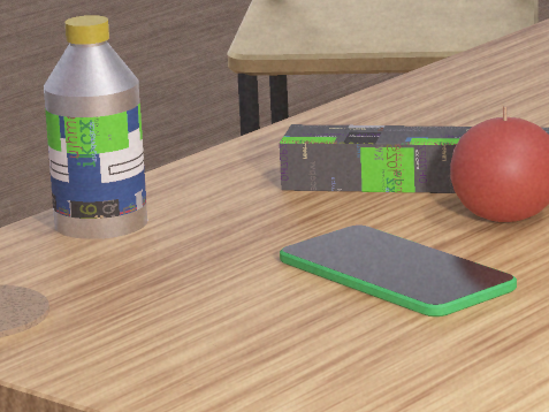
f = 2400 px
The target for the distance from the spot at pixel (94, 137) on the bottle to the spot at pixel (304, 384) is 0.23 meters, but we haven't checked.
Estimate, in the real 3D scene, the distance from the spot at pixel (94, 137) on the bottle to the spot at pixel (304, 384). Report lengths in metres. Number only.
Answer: 0.32
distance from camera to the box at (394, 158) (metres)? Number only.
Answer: 1.74
